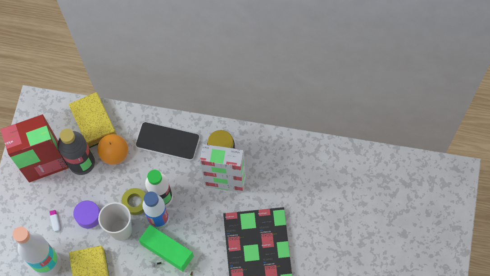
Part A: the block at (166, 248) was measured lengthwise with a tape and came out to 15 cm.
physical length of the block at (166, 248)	15 cm.
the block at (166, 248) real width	6 cm.
